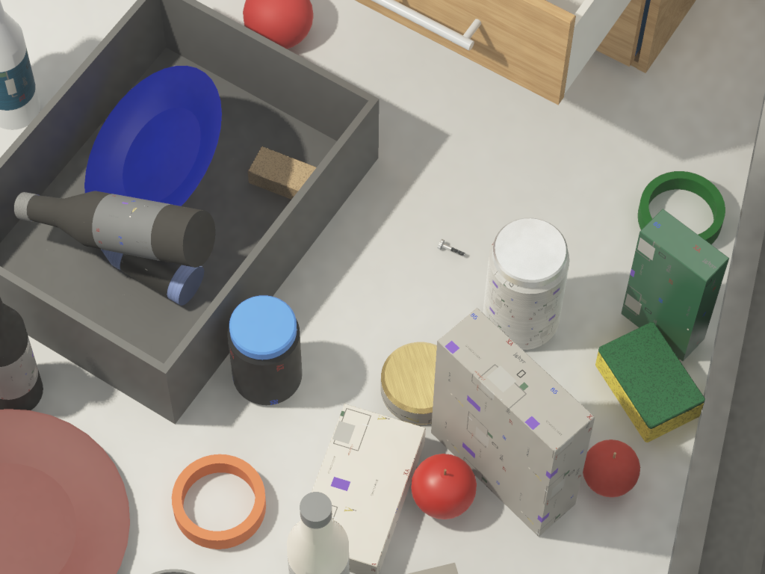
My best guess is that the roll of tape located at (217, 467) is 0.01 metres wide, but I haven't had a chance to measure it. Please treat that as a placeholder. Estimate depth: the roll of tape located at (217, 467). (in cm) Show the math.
Actual span ≈ 9.6 cm
Edges: (172, 501), (265, 501)
Span in pixels = 265 - 172 = 93 px
Focal length ≈ 2090 px
Distance = focal length · actual span / span in pixels = 2090 · 9.6 / 93 = 215.7 cm
